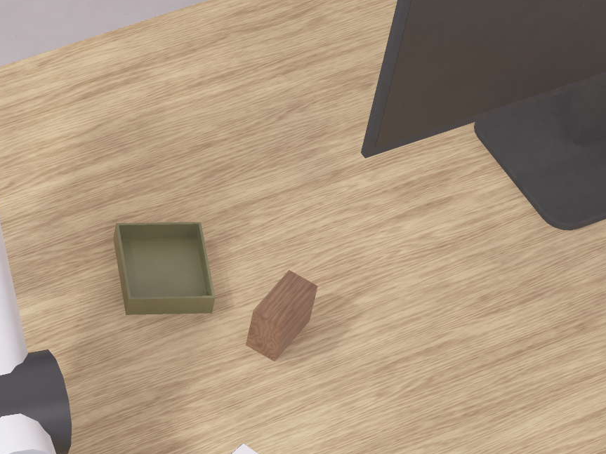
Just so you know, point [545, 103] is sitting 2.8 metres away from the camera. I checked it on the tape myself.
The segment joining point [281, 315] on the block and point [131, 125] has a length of 0.25 metres.
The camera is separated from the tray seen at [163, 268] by 2.62 metres.
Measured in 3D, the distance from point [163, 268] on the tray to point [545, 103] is 0.38 metres.
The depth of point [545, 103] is 2.8 metres.
